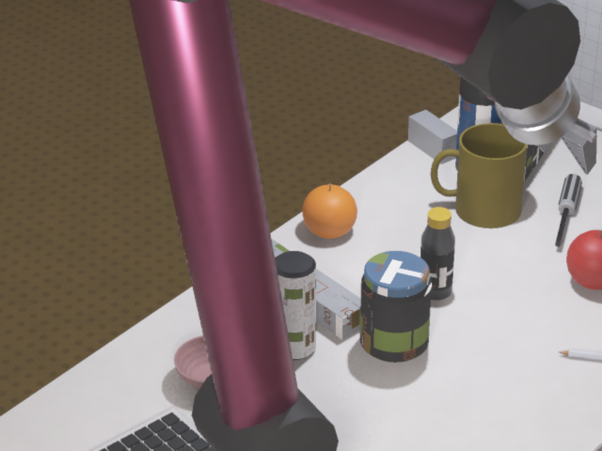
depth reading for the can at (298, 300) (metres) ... 2.01
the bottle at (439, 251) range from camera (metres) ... 2.12
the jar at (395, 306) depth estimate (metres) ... 2
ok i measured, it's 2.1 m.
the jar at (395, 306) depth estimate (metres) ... 2.1
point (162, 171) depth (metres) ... 3.68
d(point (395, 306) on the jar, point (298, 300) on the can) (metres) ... 0.12
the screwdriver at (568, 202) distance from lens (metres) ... 2.41
